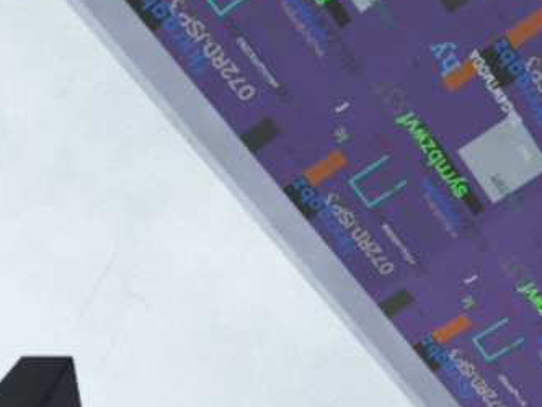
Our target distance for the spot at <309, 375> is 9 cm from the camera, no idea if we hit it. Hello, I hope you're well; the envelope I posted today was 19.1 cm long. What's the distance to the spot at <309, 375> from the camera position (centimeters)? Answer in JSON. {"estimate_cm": 19.1}
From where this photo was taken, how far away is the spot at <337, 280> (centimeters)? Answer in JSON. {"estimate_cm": 19.4}
